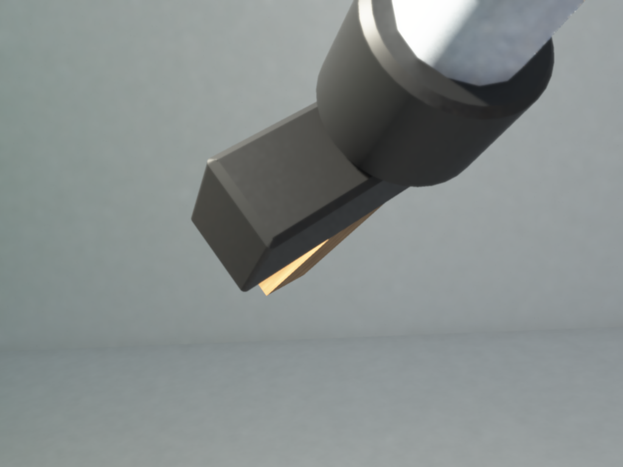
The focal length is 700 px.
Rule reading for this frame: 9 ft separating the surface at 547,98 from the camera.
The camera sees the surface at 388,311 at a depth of 10 ft.
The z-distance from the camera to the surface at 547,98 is 9 ft.
